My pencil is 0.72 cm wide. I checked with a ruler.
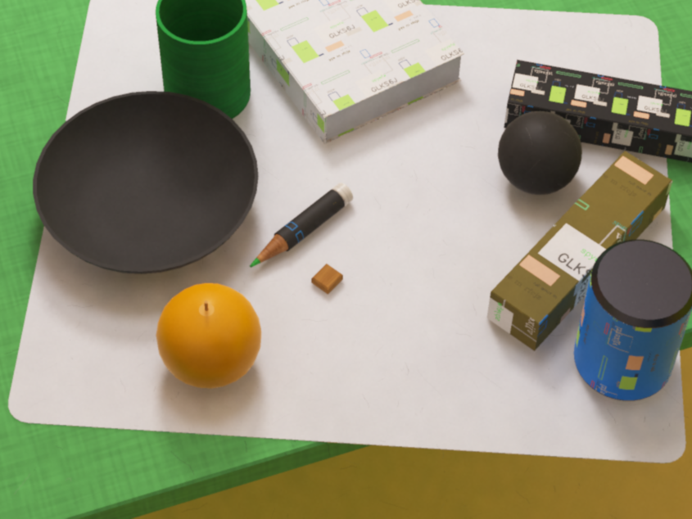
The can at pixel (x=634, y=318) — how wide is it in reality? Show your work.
Depth ~ 121.1 cm
Edge pixels: (584, 305), (683, 335)
Apparent span = sqrt((683 - 584)**2 + (335 - 305)**2) = 103 px
Focal length ~ 1720 px
Real span = depth * apparent span / focal length = 121.1 * 103 / 1720 = 7.3 cm
